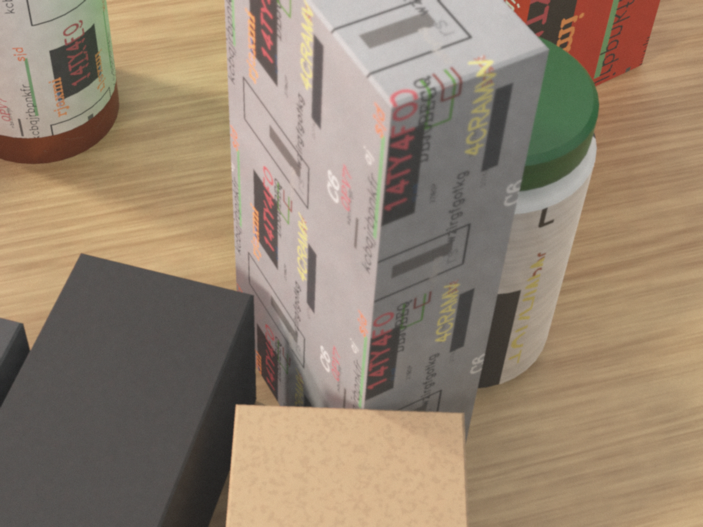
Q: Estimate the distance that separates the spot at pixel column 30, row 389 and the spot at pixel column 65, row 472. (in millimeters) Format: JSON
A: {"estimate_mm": 31}
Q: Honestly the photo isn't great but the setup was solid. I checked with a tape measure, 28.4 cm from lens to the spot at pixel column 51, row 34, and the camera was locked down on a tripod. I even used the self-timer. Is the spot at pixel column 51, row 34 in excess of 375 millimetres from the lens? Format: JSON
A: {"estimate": false}
